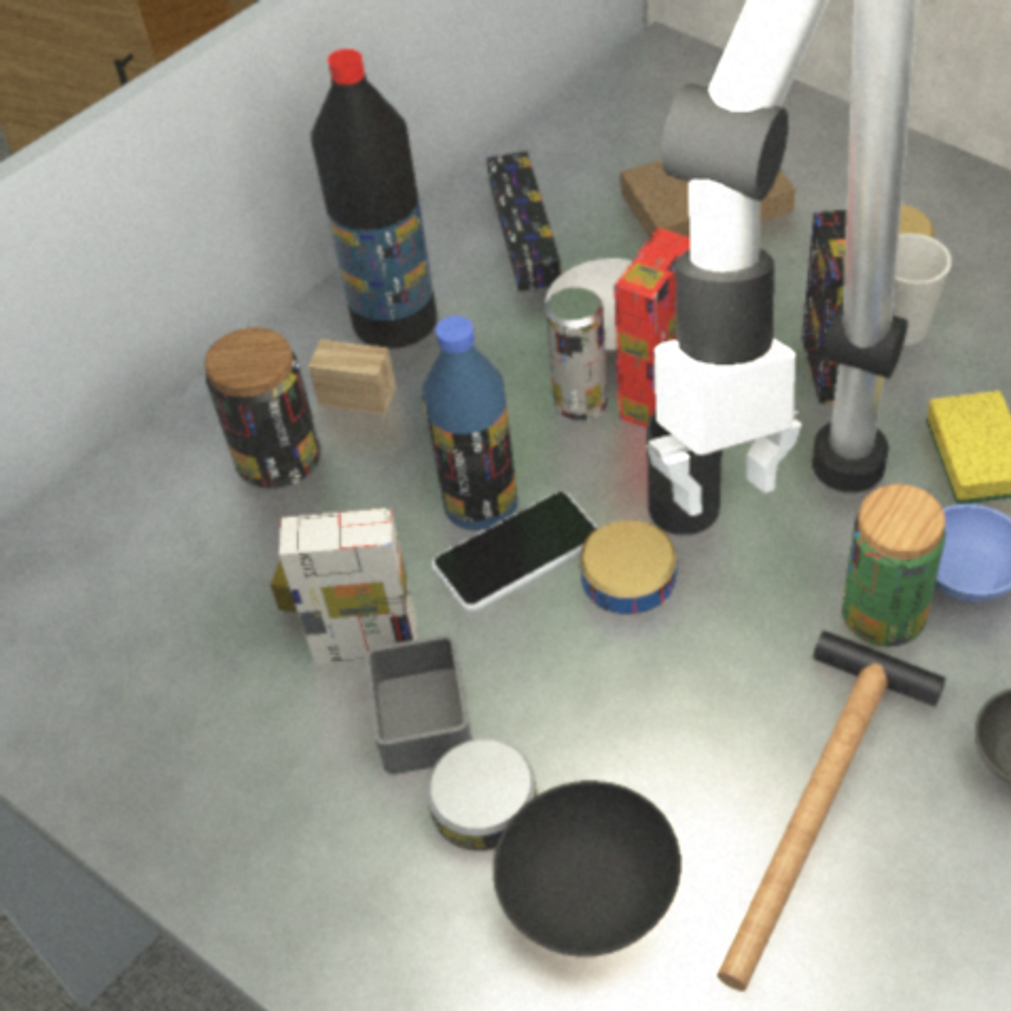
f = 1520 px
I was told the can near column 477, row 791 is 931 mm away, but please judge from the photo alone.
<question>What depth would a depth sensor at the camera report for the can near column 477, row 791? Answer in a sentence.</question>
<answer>The depth of the can near column 477, row 791 is 1178 mm.</answer>
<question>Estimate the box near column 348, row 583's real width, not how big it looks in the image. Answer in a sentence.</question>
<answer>Edge to edge, the box near column 348, row 583 spans 91 mm.</answer>
